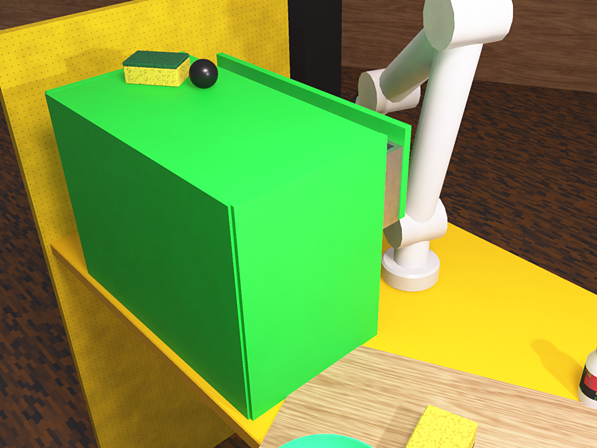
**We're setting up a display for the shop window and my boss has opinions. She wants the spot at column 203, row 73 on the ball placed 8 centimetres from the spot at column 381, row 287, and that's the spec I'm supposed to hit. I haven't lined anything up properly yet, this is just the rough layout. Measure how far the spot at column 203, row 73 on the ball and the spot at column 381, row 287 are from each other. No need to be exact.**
45 centimetres

